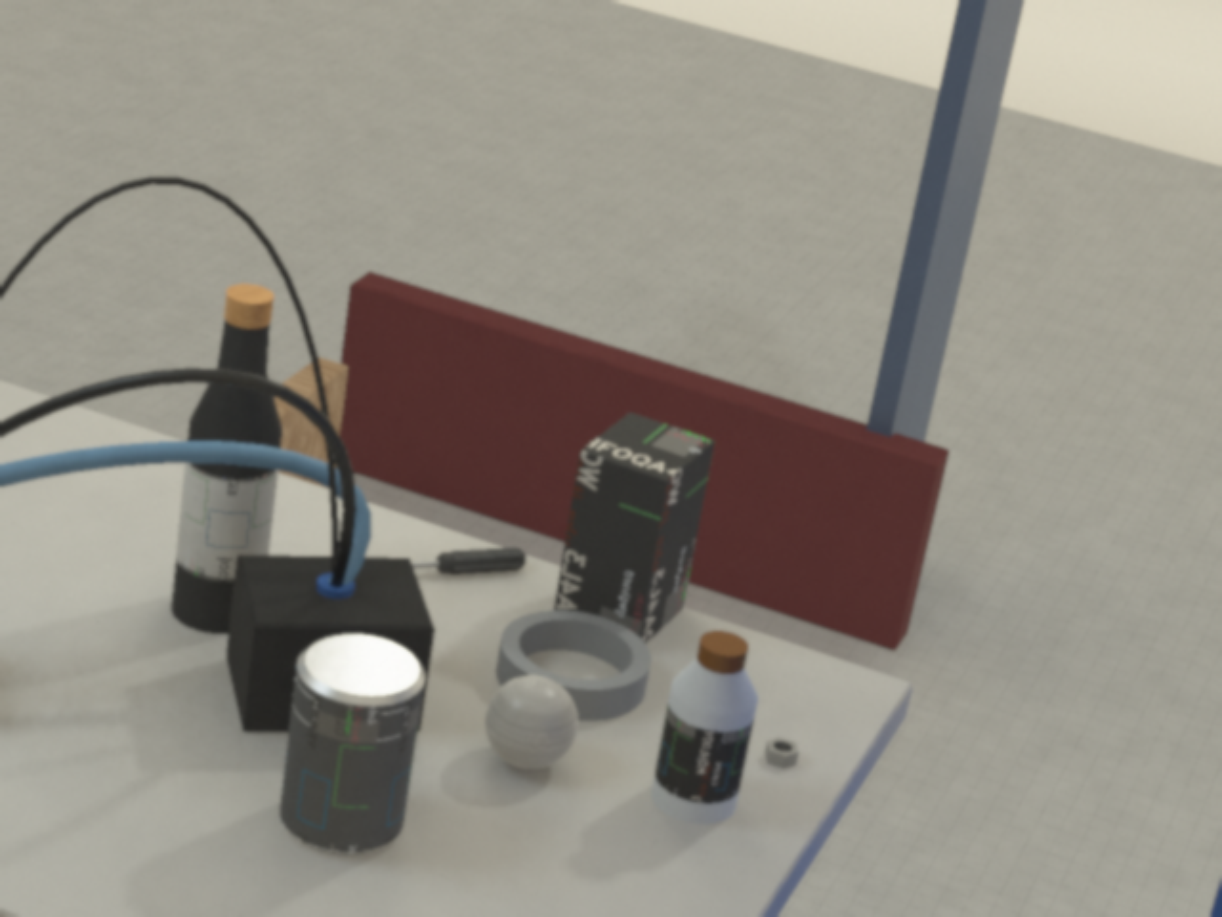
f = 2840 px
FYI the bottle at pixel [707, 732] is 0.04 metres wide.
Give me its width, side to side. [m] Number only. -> 0.04
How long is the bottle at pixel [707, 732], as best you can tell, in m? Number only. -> 0.09
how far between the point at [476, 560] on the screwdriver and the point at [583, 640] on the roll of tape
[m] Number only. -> 0.09
